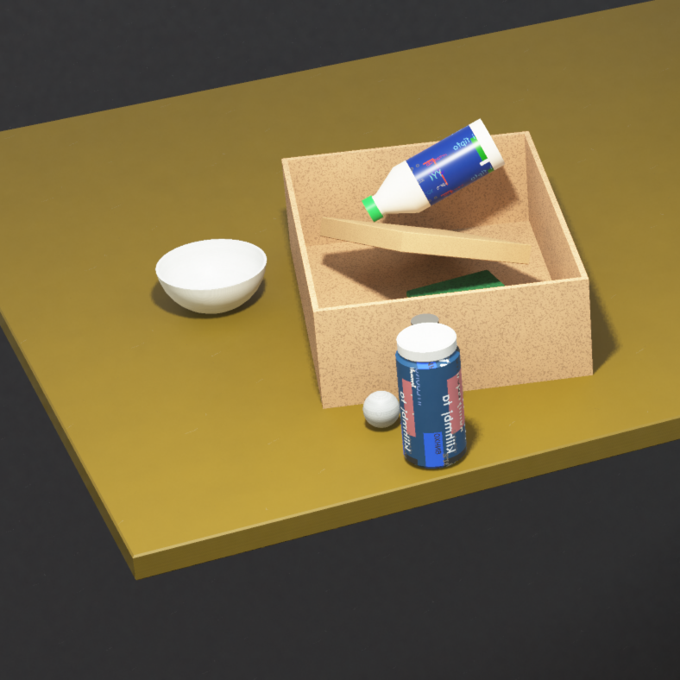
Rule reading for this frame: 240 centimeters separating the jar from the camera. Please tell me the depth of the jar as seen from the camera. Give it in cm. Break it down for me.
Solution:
Depth = 240.0 cm, as given
So the depth is 240.0 cm.
